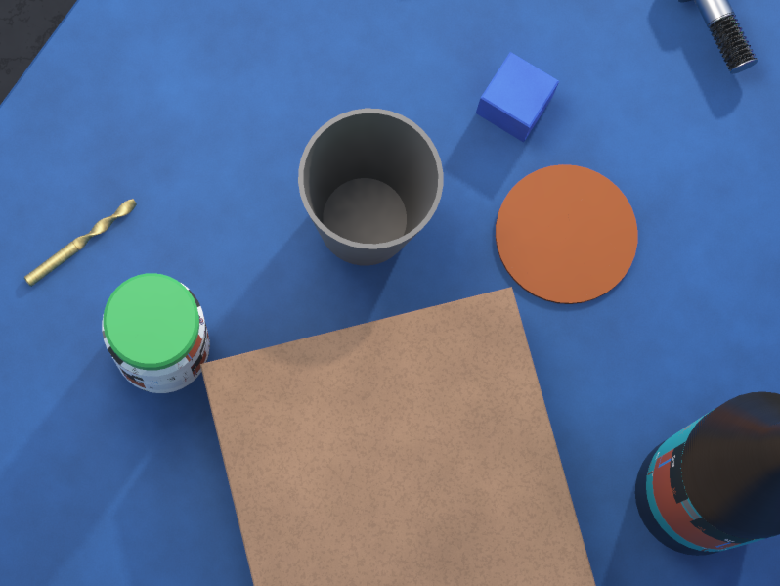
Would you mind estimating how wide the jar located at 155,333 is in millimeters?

59mm.

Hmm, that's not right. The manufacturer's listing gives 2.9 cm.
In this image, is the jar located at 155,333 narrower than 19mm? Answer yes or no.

No.

